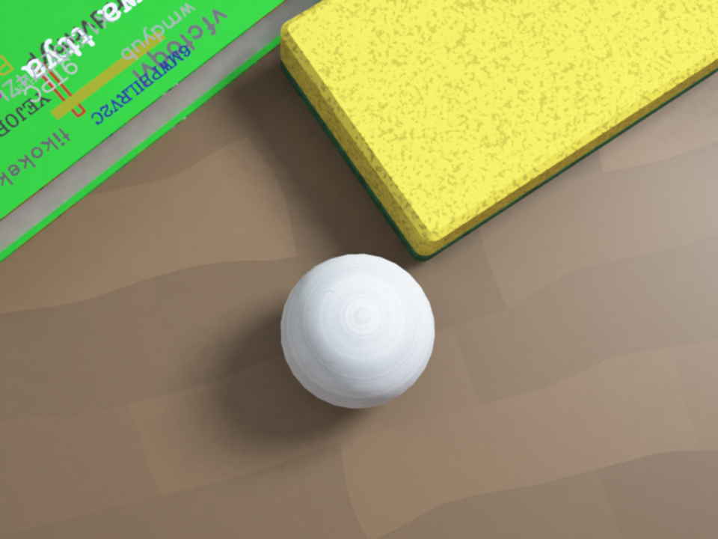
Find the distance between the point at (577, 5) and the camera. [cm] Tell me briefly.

Looks like 31.1 cm.

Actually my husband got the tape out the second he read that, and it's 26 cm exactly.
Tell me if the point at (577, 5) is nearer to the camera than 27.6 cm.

Yes

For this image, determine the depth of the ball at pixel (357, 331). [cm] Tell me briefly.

The camera is 22.7 cm from the ball at pixel (357, 331).

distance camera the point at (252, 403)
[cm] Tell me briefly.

The camera is 25.5 cm from the point at (252, 403).

